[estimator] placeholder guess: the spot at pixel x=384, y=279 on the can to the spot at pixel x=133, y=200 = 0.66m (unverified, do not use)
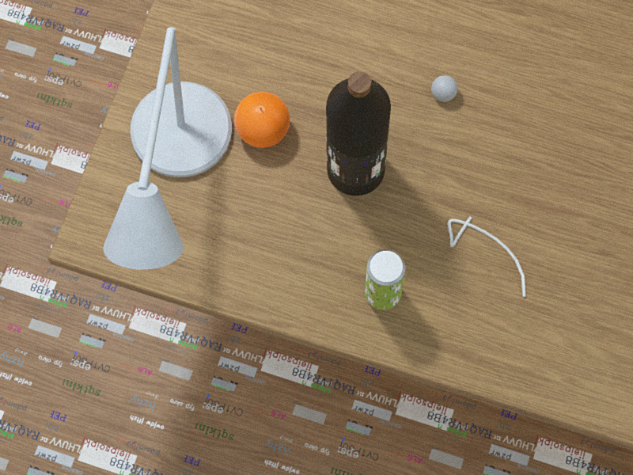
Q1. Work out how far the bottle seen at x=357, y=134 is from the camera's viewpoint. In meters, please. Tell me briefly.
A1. The depth of the bottle seen at x=357, y=134 is 1.91m.

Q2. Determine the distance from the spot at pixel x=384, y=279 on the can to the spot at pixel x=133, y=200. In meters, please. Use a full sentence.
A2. The 3D distance between the spot at pixel x=384, y=279 on the can and the spot at pixel x=133, y=200 comes to 0.37m.

